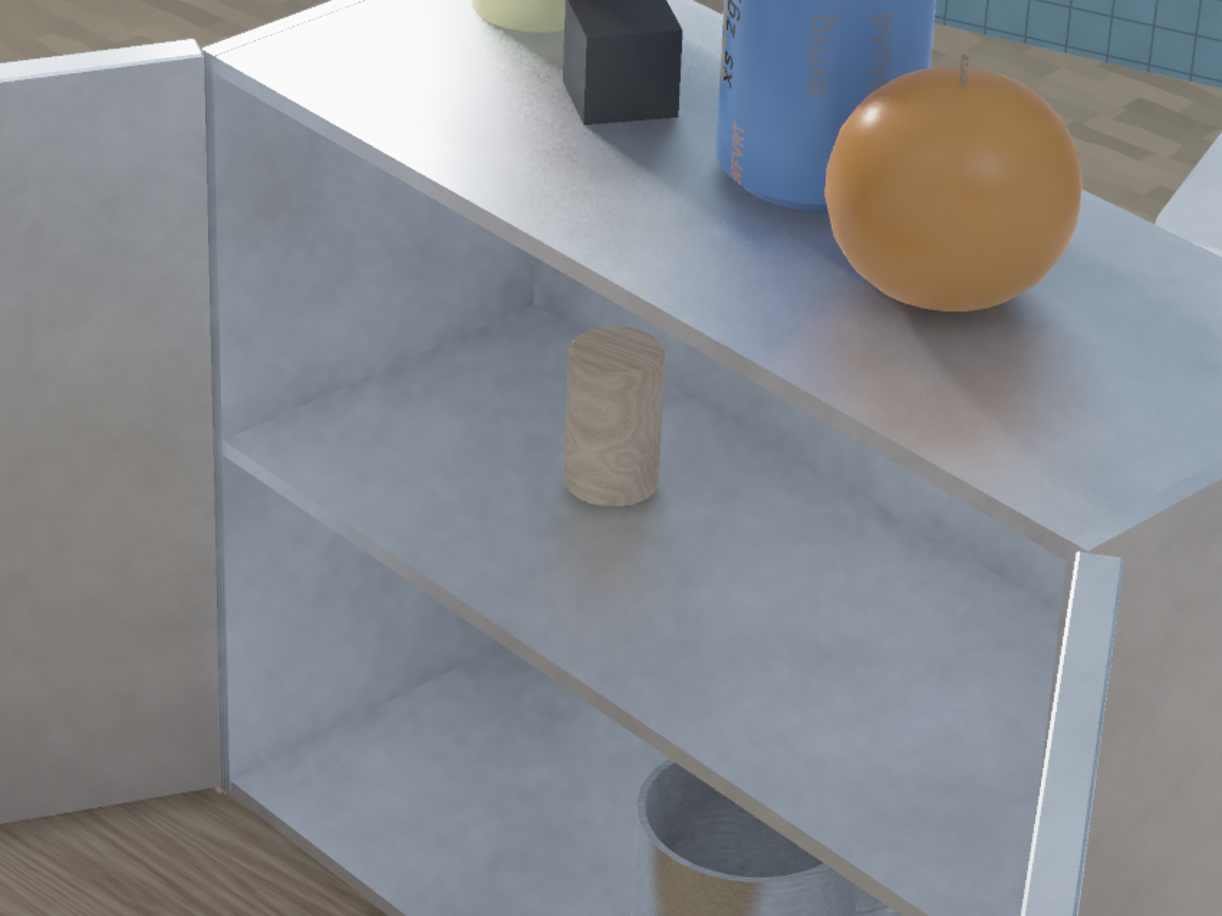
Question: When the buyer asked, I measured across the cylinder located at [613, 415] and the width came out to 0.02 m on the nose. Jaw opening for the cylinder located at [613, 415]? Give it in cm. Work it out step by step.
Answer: Actual size = 2.0 cm (your figure)
There's nothing to calculate: the width is 2.0 cm.
